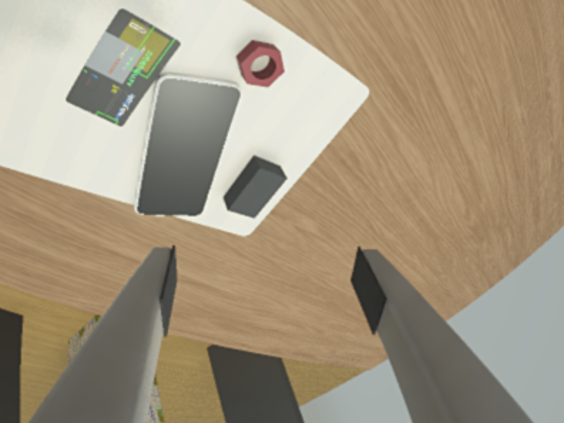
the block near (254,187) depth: 14 inches
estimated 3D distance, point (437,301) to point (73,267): 31 inches
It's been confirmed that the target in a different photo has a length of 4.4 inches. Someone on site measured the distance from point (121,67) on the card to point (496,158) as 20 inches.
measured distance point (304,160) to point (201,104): 5 inches
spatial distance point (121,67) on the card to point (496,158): 20 inches
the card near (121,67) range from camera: 10 inches
